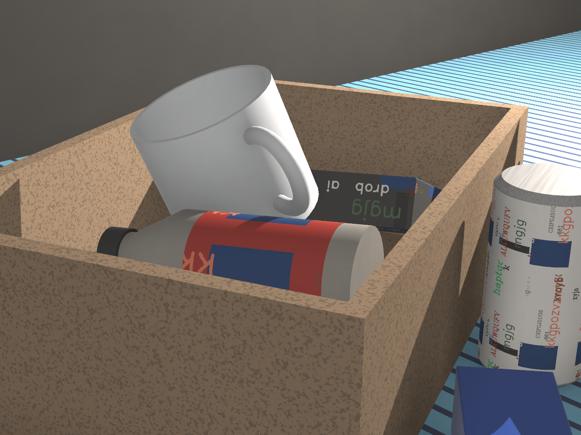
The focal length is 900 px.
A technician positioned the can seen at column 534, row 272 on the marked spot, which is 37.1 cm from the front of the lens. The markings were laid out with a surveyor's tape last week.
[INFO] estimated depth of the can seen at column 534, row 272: 37.1 cm
